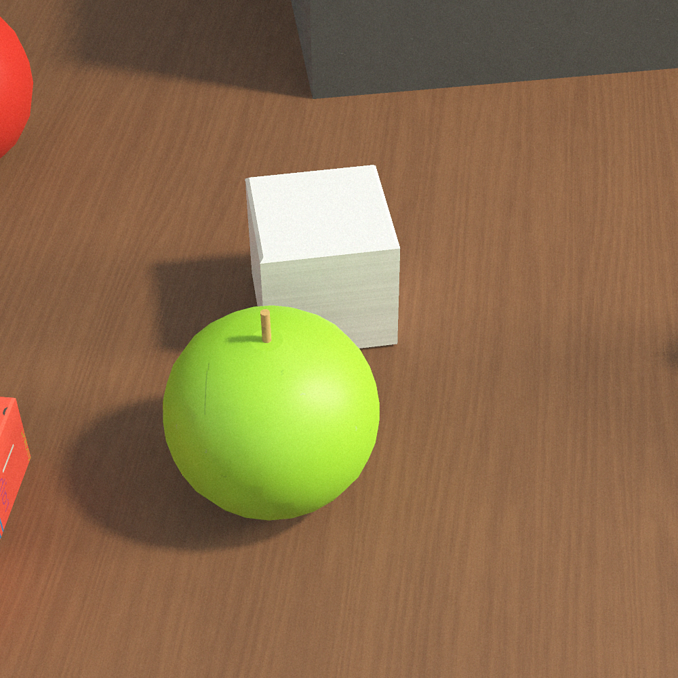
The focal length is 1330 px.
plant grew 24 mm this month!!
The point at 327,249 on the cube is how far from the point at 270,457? 83 mm
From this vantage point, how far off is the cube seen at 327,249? 408 mm
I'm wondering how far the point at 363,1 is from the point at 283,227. 143 mm
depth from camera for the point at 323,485 360 mm
